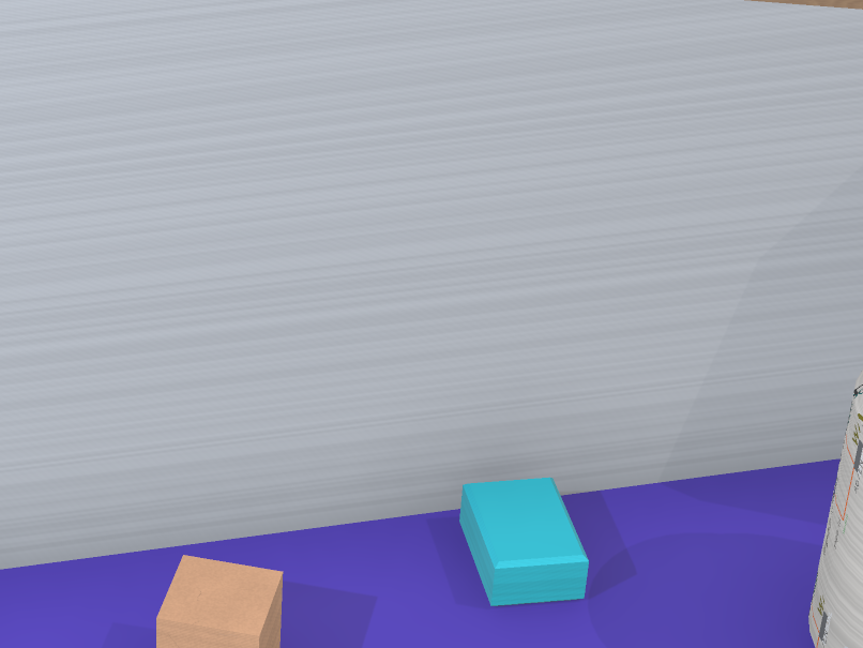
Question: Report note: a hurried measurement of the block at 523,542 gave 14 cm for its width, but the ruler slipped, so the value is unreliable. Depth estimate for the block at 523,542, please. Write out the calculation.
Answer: Actual size: about 3.2 cm
Edges: (469, 545), (578, 537)
Size in pixels = sqrt((578 - 469)^2 + (545 - 537)^2) = 109 px
Focal length: about 2430 px
Depth = focal length * actual size / size in pixels = 2430 * 3.2 / 109 = 71.3 cm
